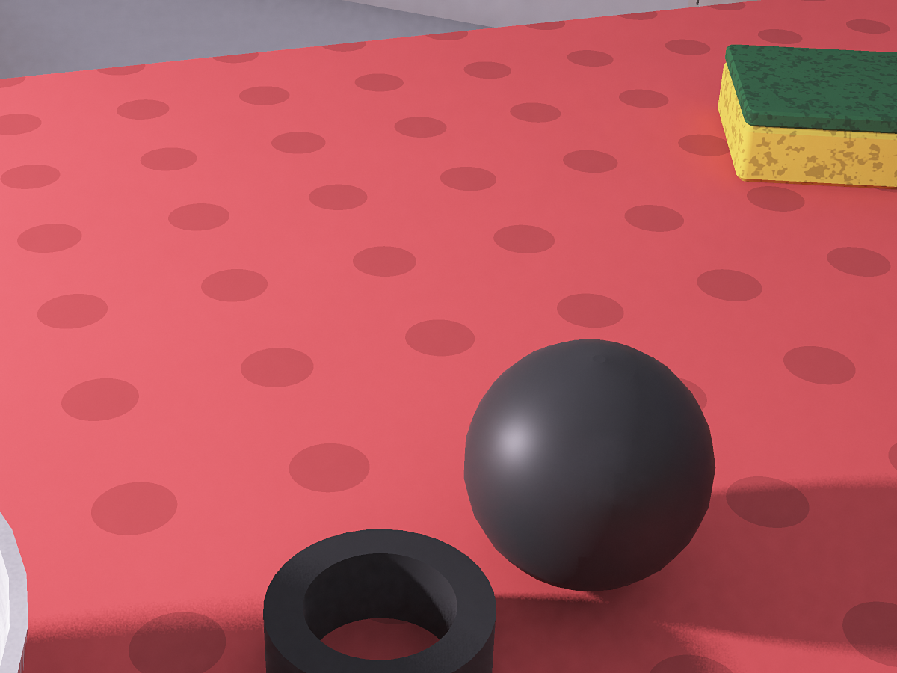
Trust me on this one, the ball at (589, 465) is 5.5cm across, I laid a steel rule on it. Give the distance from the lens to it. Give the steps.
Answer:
True size ≈ 5.5 cm (from the question)
Endpoints: (499, 376), (677, 553)
Apparent size = √((677 - 499)² + (553 - 376)²) = 251 px
Focal length ≈ 1370 px
Distance from the camera = focal length · true size / apparent size = 1370 · 5.5 / 251 = 30.0 cm
